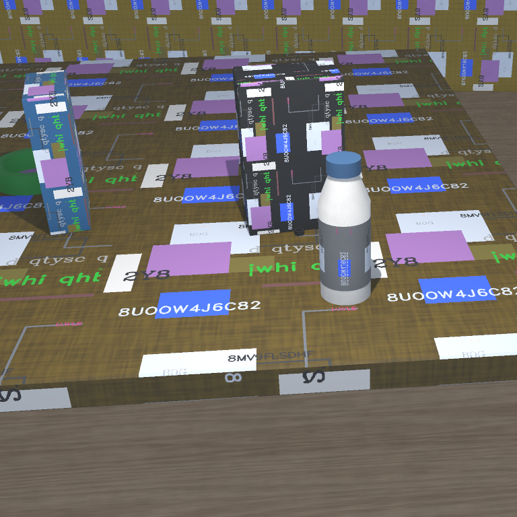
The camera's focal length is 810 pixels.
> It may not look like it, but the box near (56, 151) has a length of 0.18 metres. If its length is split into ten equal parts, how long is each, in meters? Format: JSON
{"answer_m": 0.018}
